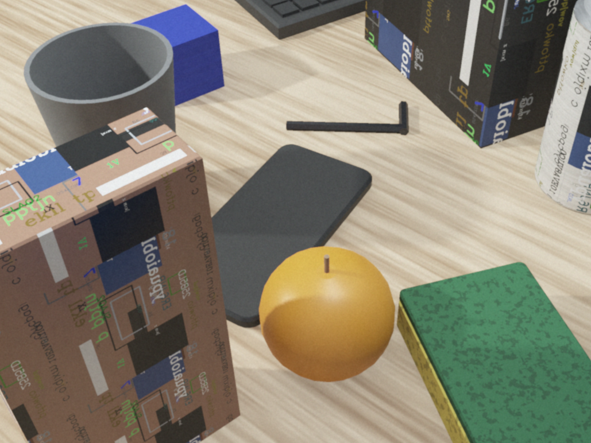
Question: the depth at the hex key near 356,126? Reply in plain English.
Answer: That's 20.8 inches.

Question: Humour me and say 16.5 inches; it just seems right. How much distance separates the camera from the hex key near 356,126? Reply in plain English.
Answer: The camera is 20.8 inches from the hex key near 356,126.

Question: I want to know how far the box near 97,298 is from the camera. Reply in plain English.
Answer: The box near 97,298 sits about 10.5 inches away.

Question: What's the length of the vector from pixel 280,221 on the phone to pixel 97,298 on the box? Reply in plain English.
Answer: It comes to 8 inches.

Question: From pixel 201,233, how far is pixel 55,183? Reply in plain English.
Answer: My estimate is 2.2 inches.

